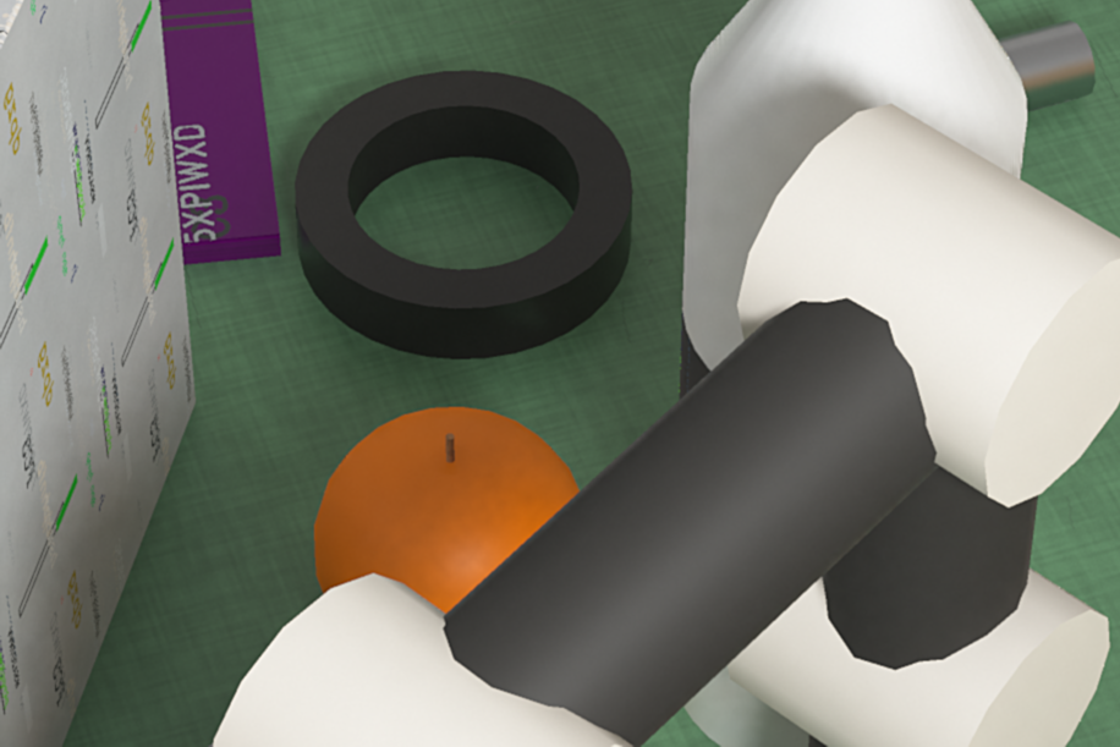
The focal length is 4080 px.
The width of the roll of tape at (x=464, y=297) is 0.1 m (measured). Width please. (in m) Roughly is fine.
0.1 m
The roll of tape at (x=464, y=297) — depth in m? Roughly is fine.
1.2 m
